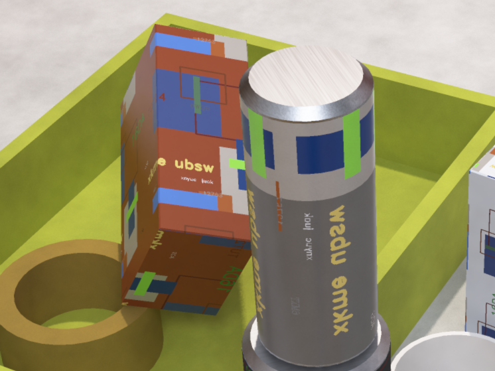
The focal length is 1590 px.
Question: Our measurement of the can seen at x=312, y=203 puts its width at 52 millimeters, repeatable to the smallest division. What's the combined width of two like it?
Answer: 104 millimeters

